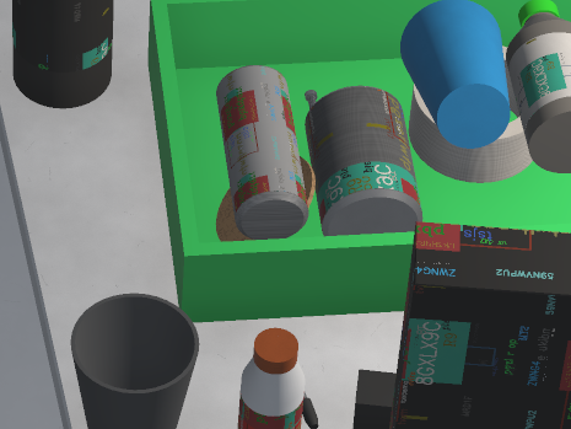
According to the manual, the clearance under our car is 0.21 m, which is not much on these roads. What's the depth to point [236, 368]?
2.5 m
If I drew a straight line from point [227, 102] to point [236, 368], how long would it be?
0.2 m
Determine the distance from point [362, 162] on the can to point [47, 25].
0.26 m
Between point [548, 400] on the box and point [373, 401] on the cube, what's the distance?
0.22 m
